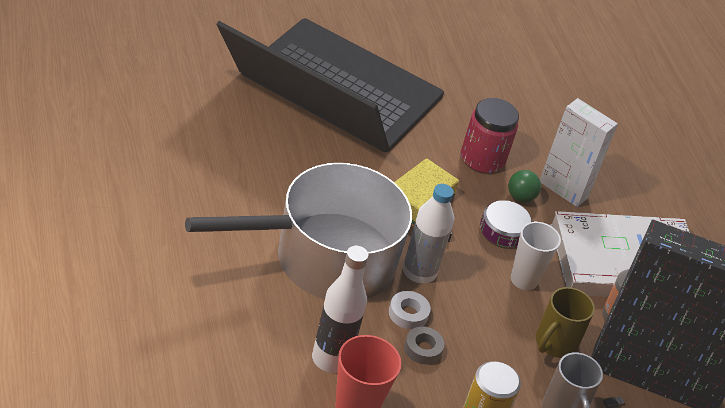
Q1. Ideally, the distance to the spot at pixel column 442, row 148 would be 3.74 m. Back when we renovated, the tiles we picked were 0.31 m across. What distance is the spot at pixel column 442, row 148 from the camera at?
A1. 2.51 m

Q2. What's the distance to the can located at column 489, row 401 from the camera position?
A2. 1.98 m

